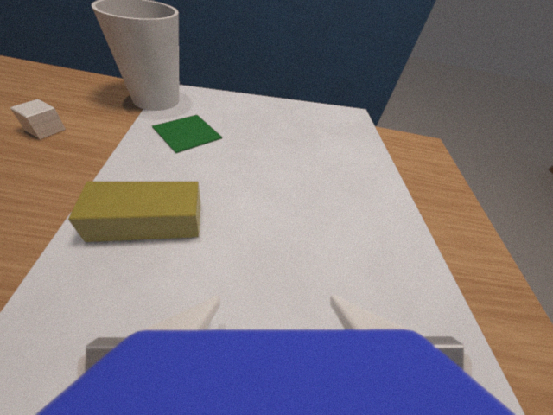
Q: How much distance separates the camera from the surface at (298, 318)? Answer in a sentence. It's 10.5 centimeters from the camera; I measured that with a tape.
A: You said it's 10.5 centimeters.
